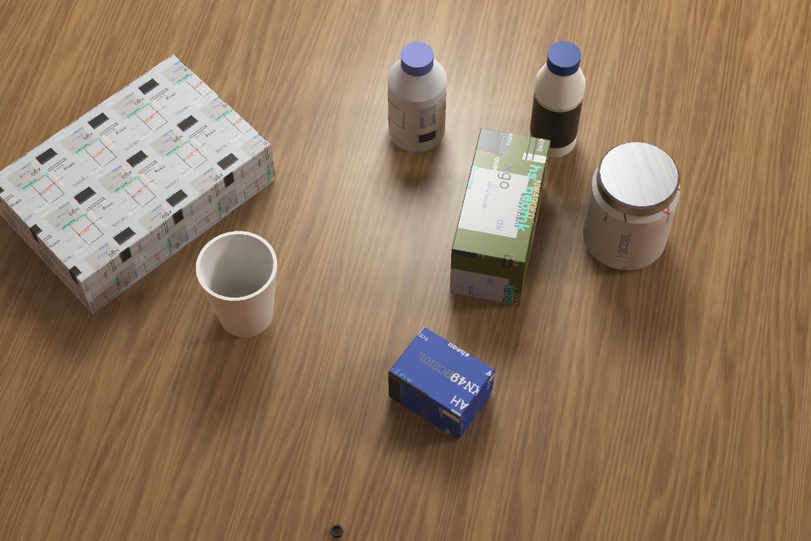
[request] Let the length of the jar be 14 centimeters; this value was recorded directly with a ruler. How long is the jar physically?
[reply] 14 centimeters
